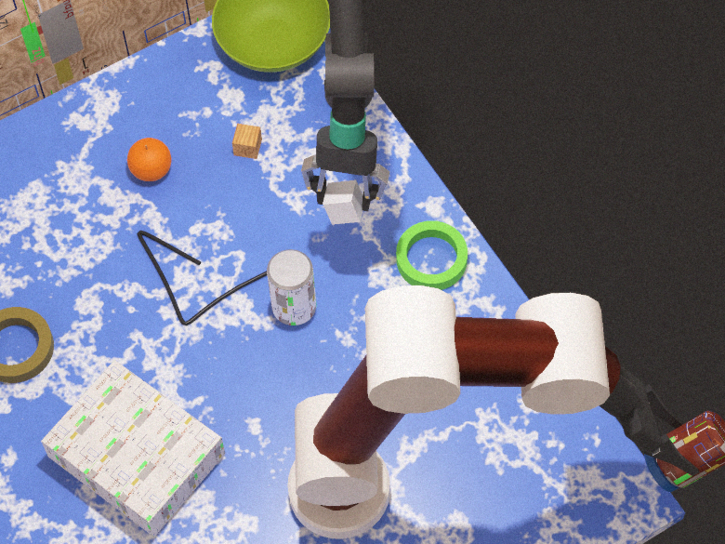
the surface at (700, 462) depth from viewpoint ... 2.46 m.
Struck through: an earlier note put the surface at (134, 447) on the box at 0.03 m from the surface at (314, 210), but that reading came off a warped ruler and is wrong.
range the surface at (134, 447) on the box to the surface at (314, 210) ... 0.48 m.
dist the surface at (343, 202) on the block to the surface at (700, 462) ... 0.61 m.
